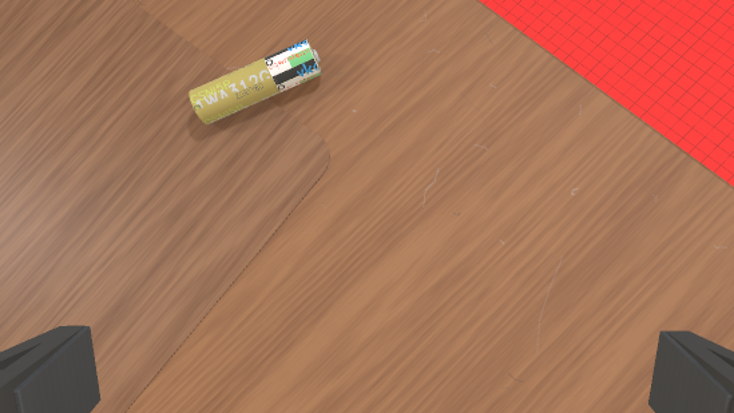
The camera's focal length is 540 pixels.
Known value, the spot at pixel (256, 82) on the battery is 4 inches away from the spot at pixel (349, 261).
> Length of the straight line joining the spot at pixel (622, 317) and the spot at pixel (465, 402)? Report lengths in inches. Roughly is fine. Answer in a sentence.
As the crow flies, the spot at pixel (622, 317) to the spot at pixel (465, 402) is 3 inches.
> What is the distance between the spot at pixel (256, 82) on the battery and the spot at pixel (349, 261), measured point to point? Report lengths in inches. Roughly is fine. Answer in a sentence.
The distance from the spot at pixel (256, 82) on the battery to the spot at pixel (349, 261) is 4 inches.
